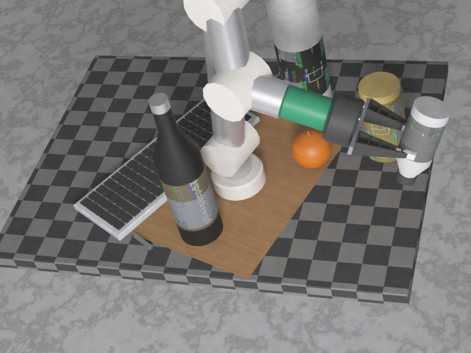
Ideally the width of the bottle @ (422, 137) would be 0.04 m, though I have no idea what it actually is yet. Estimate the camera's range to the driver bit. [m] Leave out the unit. 1.65
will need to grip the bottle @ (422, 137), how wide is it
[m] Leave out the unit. 0.05
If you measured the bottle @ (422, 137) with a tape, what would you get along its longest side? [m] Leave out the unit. 0.14
